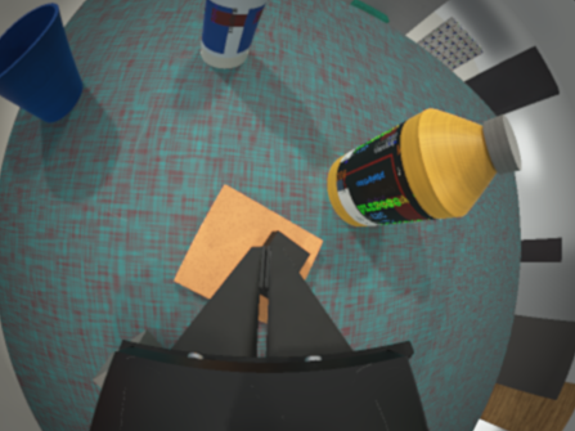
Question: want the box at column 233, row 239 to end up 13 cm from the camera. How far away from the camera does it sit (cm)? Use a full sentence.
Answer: The distance between the lens and the box at column 233, row 239 is 14.1 cm.

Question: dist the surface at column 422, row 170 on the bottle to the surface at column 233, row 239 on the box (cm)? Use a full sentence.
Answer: Measured in 3D, the distance from the surface at column 422, row 170 on the bottle to the surface at column 233, row 239 on the box is 11.8 cm.

